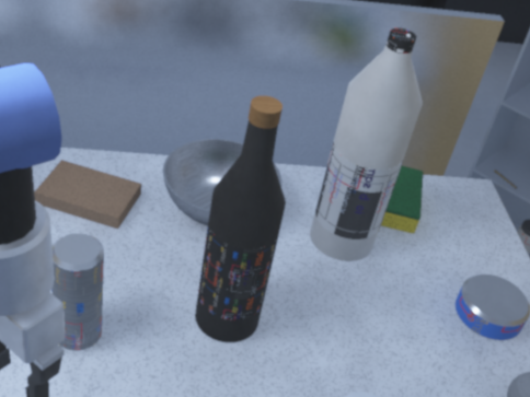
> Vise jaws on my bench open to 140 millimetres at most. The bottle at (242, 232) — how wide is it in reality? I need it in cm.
7.2 cm
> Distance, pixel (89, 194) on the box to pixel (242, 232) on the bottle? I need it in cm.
31.7 cm
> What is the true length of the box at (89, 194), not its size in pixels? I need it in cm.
12.5 cm
